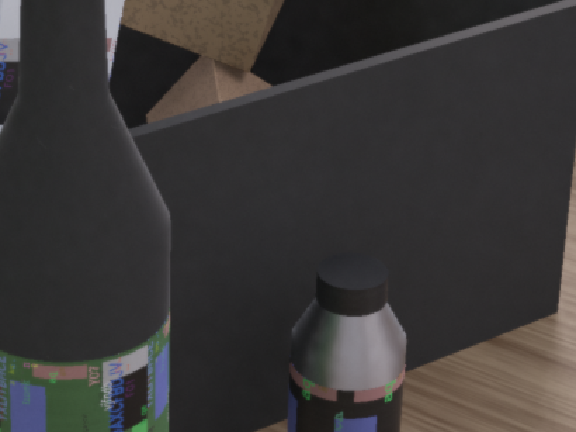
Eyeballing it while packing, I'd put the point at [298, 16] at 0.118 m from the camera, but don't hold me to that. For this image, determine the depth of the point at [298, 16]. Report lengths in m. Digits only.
1.206
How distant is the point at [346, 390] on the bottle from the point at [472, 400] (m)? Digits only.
0.127
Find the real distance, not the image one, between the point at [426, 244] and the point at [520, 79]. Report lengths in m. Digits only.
0.087
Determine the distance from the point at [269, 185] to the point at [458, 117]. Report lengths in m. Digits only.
0.106
